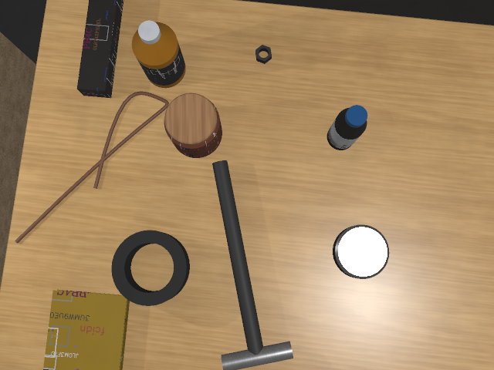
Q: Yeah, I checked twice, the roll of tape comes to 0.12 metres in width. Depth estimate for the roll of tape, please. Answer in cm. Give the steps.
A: Real size = 12.0 cm (given)
Endpoints: (115, 284), (185, 249)
Size in the image = sqrt((185 - 115)^2 + (284 - 249)^2) = 78 px
Focal length: about 560 px
Depth = focal length * real size / size in the image = 560 * 12.0 / 78 = 86.2 cm
